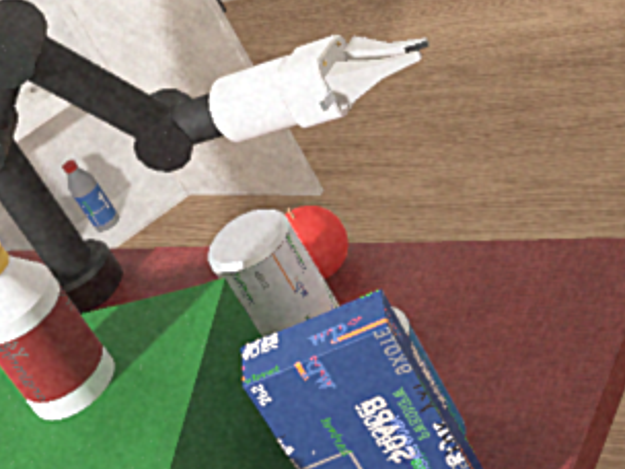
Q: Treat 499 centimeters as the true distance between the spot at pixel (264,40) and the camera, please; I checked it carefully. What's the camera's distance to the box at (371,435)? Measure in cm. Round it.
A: 134 centimeters from the camera.
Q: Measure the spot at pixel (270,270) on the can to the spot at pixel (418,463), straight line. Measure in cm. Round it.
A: I get 32 centimeters.
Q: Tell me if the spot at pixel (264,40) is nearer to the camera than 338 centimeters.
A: no
